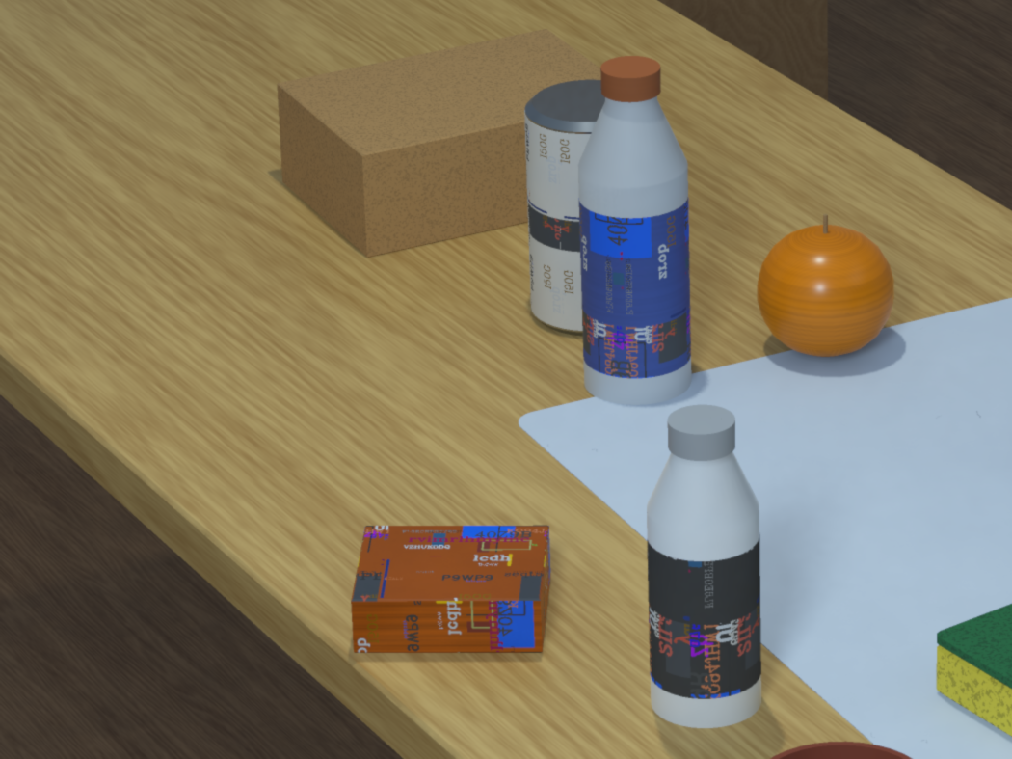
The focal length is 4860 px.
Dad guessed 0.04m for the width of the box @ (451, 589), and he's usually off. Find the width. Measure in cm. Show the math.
Distance from the camera ≈ 224.9 cm
Edge pixels: (354, 589), (548, 589)
Span in pixels = 548 − 354 = 194 px
Actual span = distance from the camera × span in pixels ÷ focal length = 224.9 × 194 ÷ 4860 = 9.0 cm
